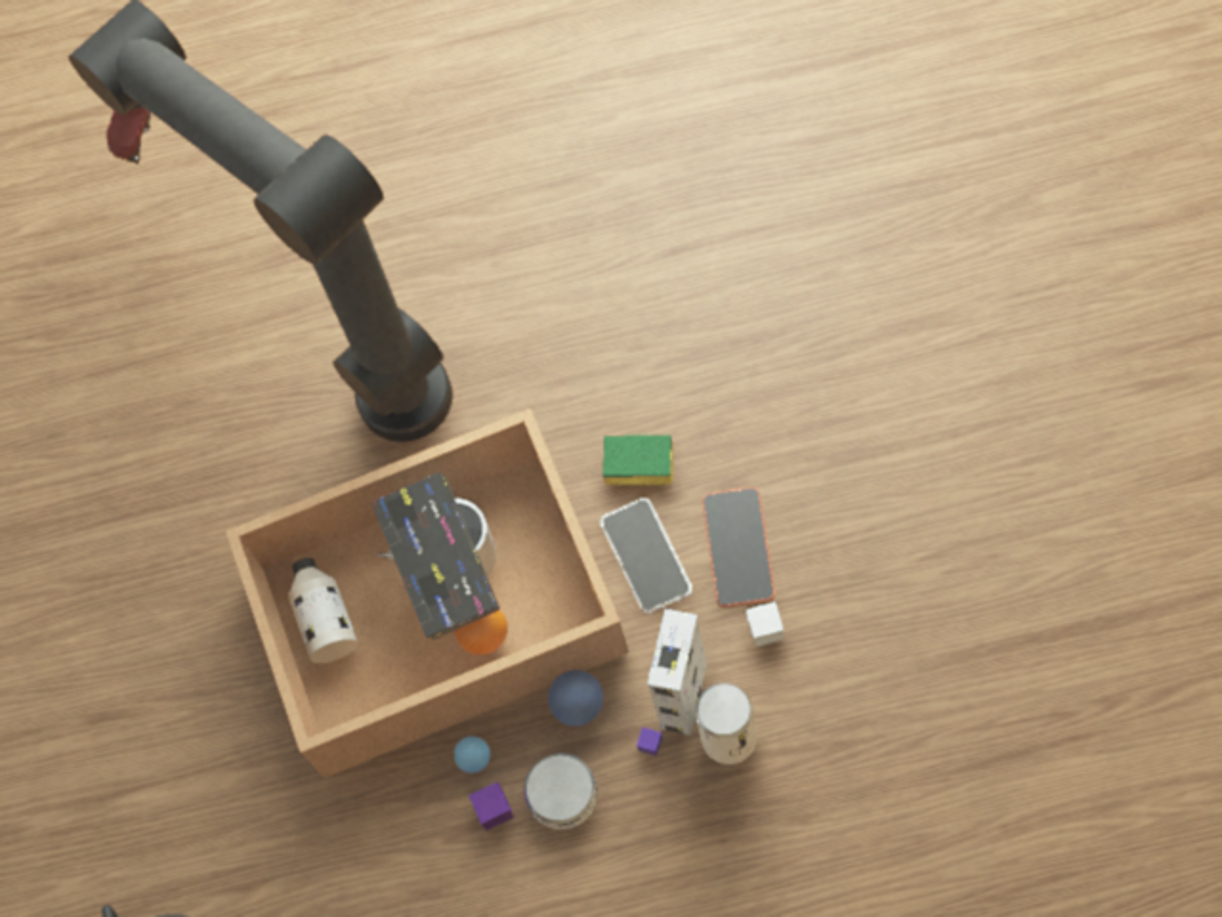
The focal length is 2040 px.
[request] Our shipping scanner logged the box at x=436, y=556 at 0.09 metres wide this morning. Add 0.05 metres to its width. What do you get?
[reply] It works out to 0.14 metres.
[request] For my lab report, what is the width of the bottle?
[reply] 0.05 metres wide.
